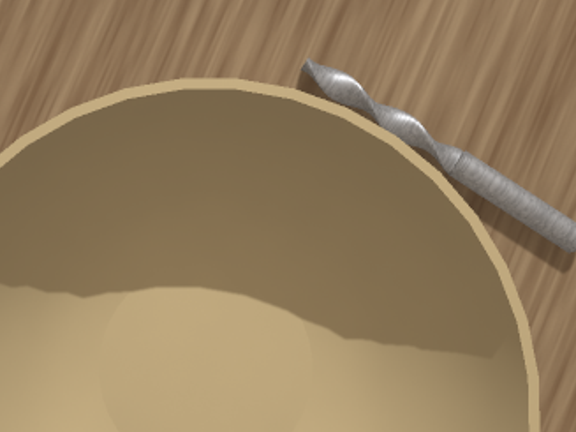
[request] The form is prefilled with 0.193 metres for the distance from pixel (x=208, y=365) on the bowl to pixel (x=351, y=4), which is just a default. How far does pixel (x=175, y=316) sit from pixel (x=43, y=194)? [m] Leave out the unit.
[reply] 0.066
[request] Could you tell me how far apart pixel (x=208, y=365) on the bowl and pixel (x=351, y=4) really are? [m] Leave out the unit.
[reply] 0.139
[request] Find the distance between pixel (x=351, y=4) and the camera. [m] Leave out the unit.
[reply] 0.273
